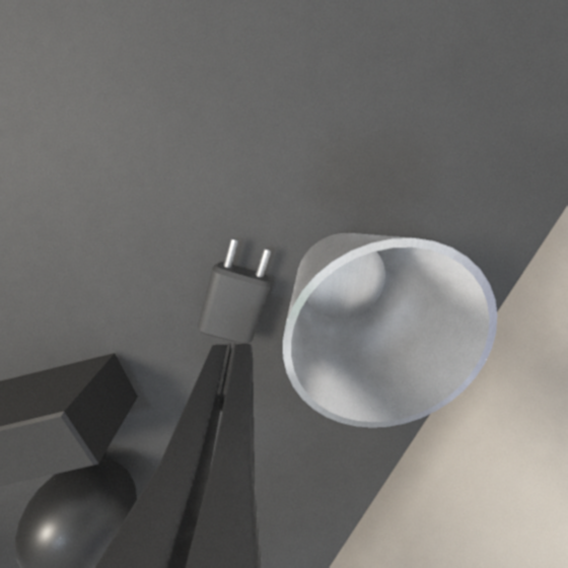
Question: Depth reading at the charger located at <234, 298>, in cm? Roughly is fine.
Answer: 16

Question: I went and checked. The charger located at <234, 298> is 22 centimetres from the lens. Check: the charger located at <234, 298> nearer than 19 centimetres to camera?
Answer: No.

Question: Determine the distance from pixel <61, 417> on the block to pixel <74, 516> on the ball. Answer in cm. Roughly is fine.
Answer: 11

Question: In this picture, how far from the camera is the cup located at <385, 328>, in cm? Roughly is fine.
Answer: 22

